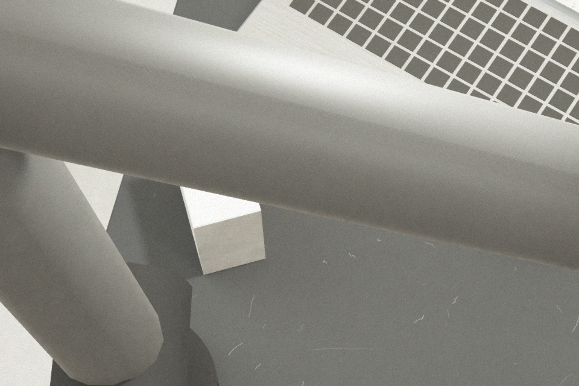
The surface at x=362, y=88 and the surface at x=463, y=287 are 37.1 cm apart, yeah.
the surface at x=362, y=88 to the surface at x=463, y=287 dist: 37.1 cm.
